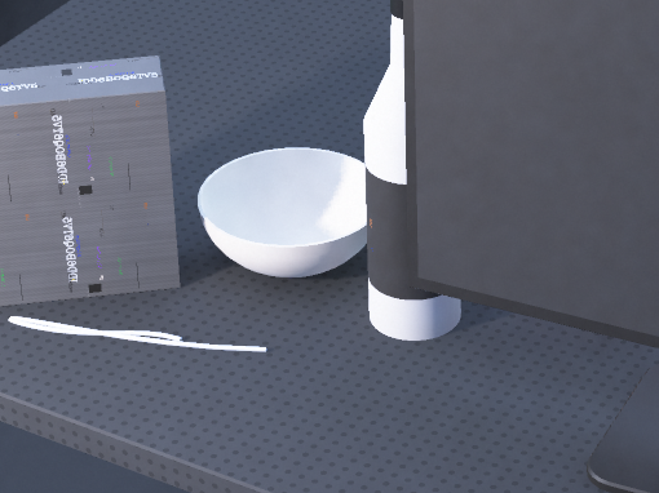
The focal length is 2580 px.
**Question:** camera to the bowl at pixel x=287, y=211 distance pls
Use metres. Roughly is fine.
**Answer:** About 2.3 m.

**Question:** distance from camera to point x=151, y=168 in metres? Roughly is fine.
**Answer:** Maybe 2.1 m.

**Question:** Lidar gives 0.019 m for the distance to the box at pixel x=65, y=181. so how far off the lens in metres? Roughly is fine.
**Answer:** It looks closer to 2.1 m, so I'd double-check that 0.019 m.

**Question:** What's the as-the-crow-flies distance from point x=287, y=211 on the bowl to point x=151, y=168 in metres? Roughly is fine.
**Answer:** Roughly 0.2 m in a straight line.

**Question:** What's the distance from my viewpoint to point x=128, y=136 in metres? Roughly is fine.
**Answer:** 2.1 m from the camera.

